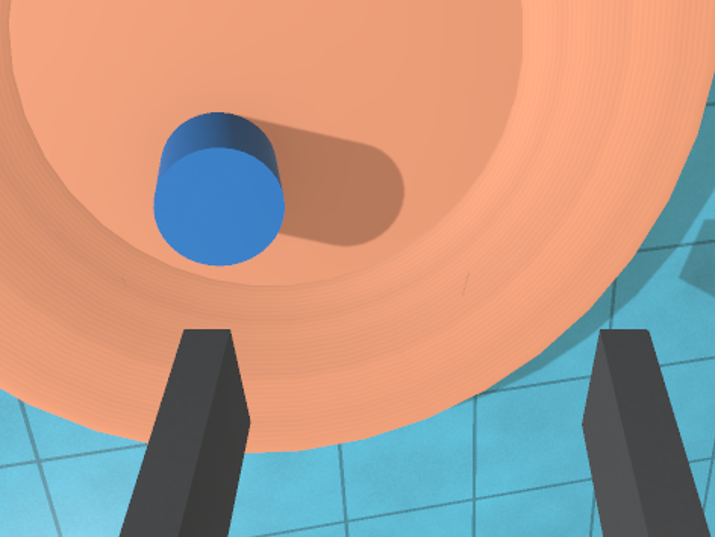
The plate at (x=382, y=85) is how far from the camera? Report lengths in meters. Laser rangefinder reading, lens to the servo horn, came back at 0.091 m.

0.203 m

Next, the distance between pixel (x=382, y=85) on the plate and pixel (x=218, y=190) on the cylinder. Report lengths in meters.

0.052 m

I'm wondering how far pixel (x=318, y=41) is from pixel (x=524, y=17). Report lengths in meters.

0.053 m

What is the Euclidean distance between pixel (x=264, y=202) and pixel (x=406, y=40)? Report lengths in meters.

0.055 m

